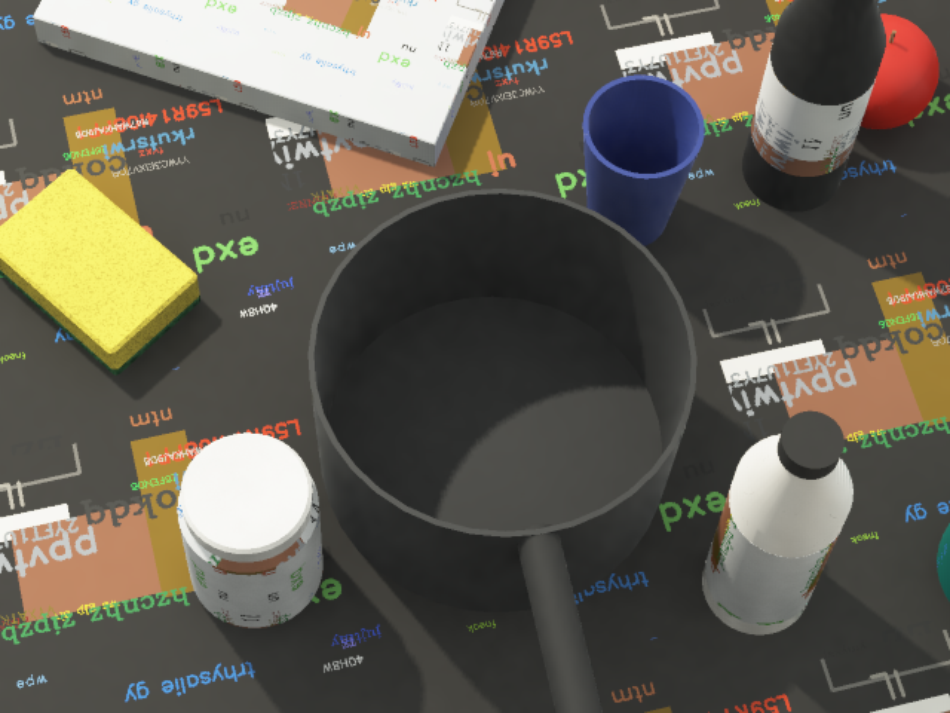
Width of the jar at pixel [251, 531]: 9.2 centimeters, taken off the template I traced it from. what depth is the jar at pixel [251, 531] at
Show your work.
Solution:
Actual span = 9.2 cm (given)
Edges: (181, 535), (320, 525)
Apparent span = √((320 - 181)² + (535 - 525)²) = 139 px
Focal length ≈ 2310 px
Distance = focal length · actual span / apparent span = 2310 · 9.2 / 139 = 152.9 cm
